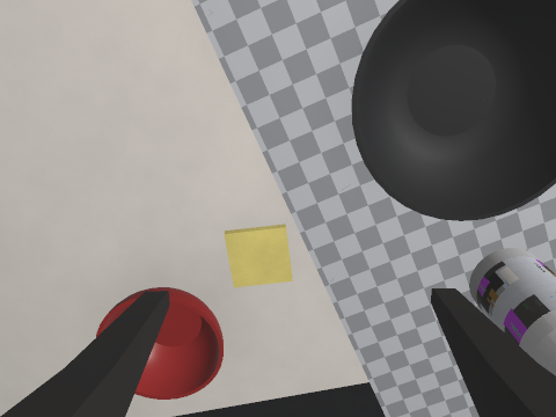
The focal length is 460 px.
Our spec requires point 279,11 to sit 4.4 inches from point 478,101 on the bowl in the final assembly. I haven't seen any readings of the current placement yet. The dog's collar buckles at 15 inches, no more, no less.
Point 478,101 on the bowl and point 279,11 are 5.7 inches apart.
